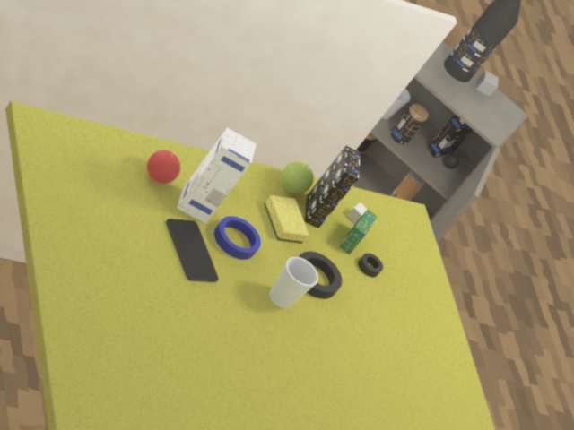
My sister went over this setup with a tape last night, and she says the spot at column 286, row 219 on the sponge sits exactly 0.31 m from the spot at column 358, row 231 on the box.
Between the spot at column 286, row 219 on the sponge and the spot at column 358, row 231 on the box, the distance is 0.31 m.
